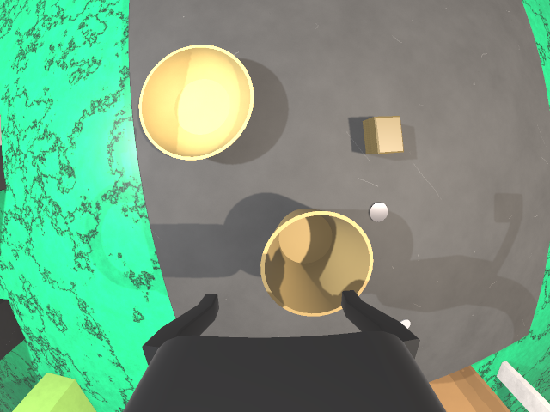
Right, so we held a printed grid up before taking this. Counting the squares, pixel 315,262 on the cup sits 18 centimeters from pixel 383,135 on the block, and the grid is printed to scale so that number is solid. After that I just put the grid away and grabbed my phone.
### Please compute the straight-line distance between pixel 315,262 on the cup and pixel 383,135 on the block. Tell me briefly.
The answer is 18 centimeters.

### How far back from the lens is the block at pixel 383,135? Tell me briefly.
29 centimeters from the camera.

